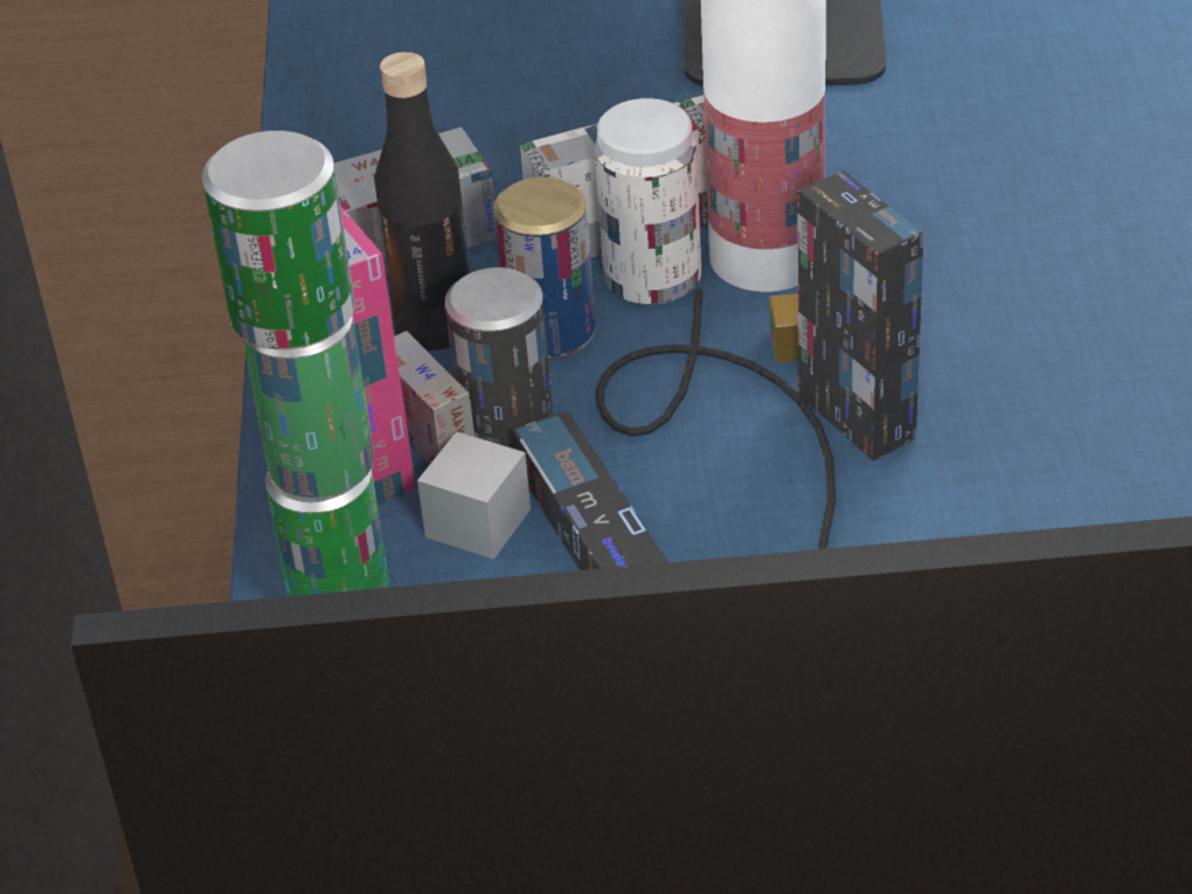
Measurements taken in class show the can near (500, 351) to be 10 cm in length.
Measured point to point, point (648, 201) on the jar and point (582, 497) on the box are 20 cm apart.
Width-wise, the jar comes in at 6 cm.
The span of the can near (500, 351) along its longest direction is 10 cm.
